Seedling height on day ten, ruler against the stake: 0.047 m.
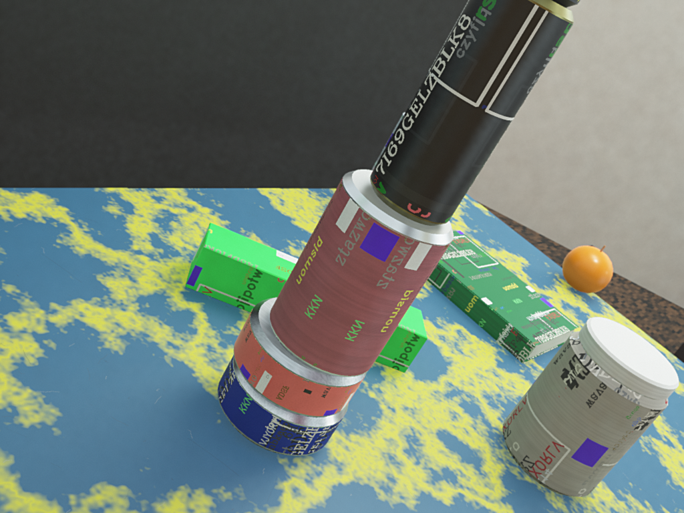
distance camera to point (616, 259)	4.319 m
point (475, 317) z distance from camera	0.803 m
